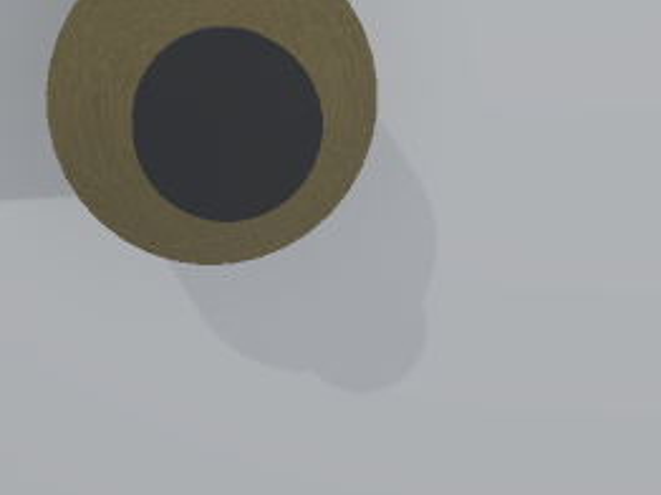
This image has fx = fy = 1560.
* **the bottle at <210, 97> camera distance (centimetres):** 24.5
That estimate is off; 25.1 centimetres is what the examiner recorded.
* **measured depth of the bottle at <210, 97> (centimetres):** 25.1
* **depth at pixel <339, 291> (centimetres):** 40.7
